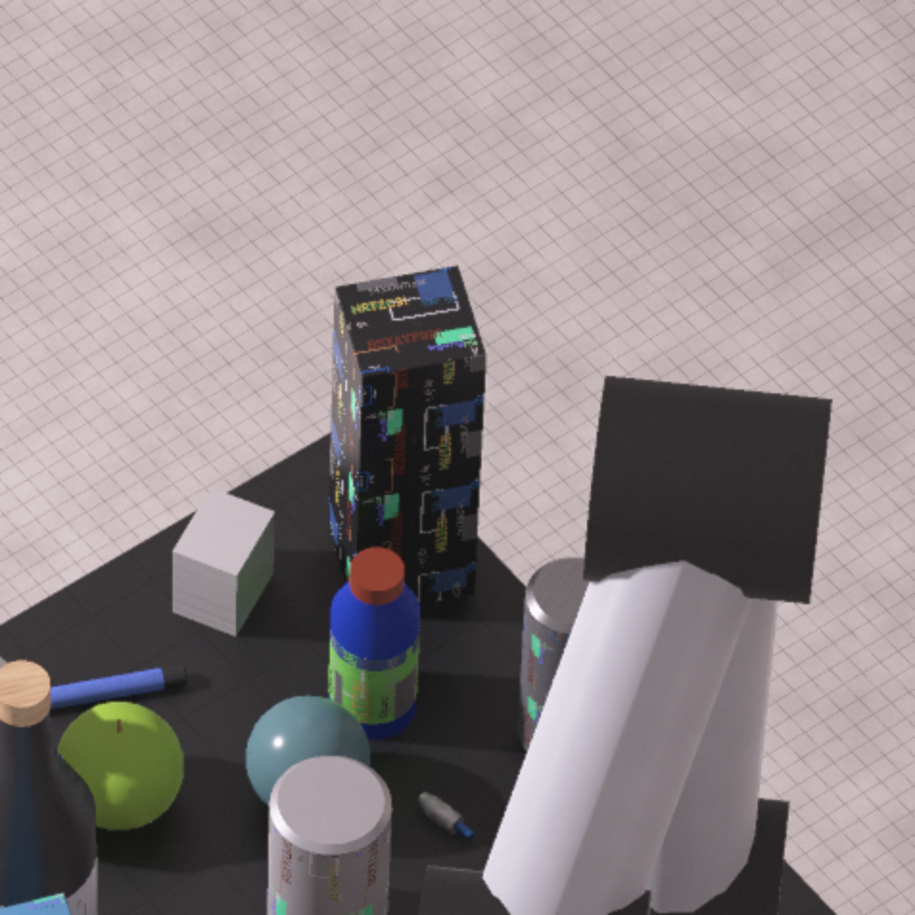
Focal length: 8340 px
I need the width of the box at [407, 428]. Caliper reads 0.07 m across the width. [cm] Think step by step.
Actual size = 7.0 cm (your figure)
Answer: 7.0 cm
